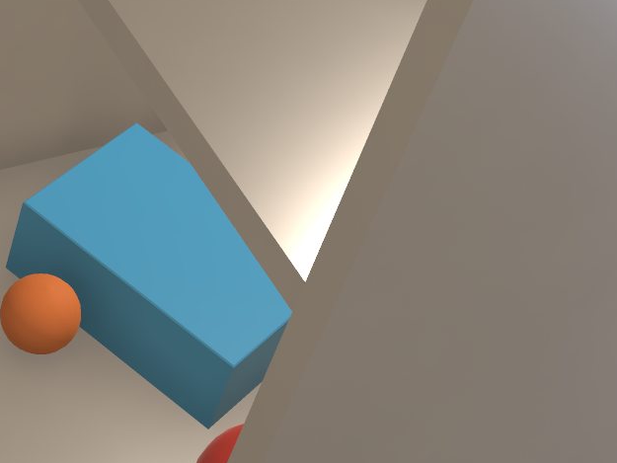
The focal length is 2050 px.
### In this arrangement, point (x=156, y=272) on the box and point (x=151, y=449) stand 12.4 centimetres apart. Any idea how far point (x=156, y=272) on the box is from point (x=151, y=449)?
12.4 centimetres

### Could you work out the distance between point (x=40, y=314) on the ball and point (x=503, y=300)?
It comes to 44.6 centimetres.

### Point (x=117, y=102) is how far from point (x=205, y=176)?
Straight line: 54.4 centimetres.

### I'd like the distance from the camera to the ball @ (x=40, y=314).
The camera is 141.5 centimetres from the ball @ (x=40, y=314).

